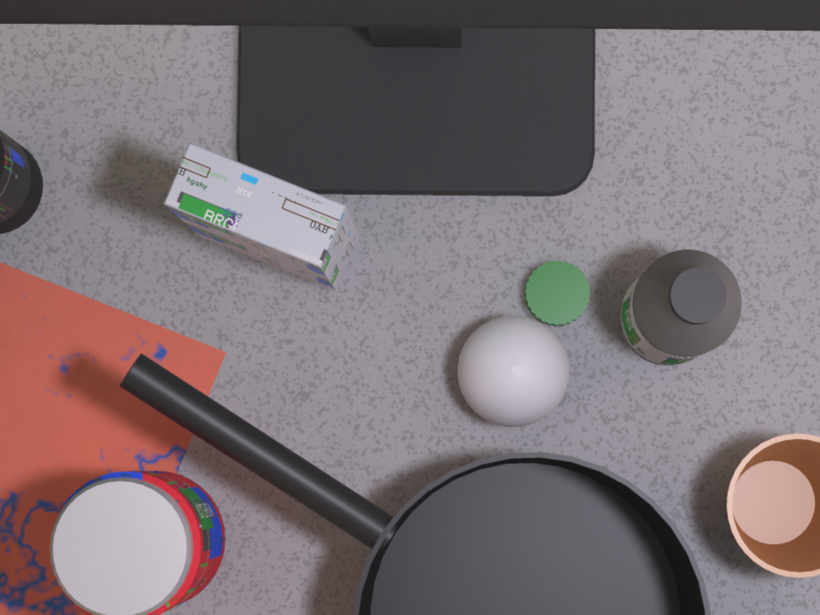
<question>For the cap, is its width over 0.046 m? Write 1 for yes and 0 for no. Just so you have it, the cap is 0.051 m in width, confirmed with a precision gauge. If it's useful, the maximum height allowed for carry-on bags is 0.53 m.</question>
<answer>1</answer>
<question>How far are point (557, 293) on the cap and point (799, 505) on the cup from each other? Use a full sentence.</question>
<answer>In the real scene, point (557, 293) on the cap and point (799, 505) on the cup are separated by 0.257 m, point to point.</answer>
